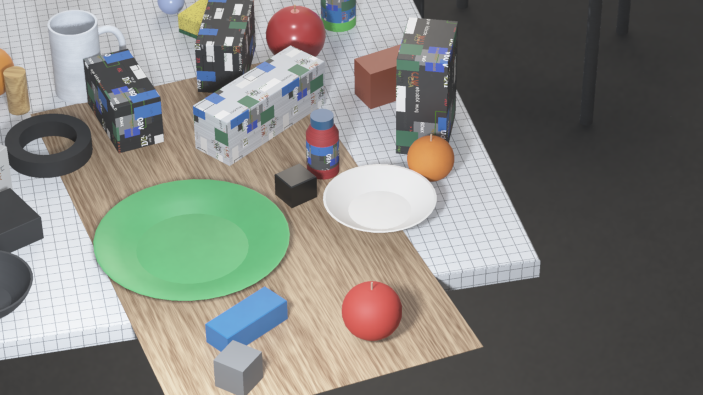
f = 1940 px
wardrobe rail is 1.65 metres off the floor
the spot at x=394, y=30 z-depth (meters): 2.79
